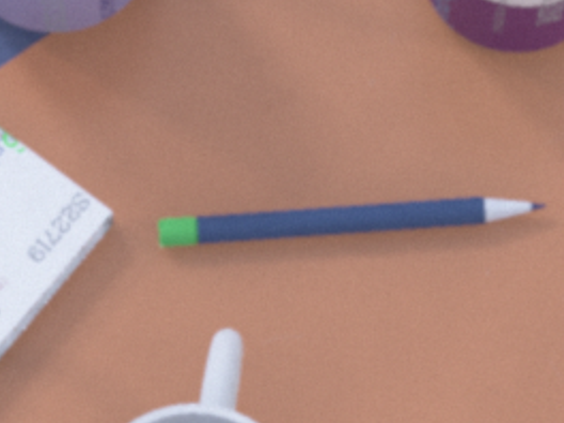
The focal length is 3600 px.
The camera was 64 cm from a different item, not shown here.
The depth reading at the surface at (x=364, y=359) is 130 cm.
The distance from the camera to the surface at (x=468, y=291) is 131 cm.
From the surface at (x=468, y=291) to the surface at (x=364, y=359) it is 5 cm.
